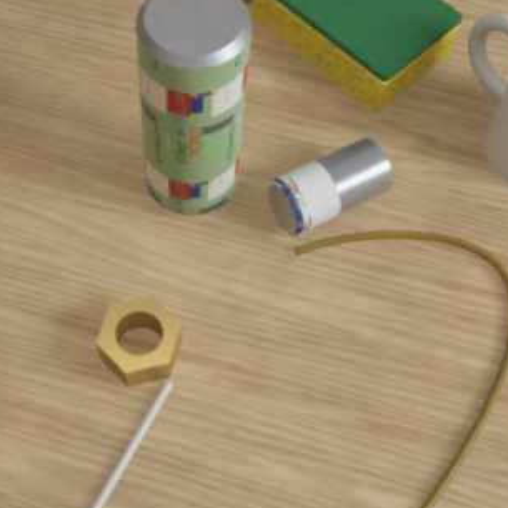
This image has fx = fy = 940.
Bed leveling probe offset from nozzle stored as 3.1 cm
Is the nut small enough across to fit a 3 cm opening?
No

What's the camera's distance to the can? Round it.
43 cm

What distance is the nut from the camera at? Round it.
49 cm

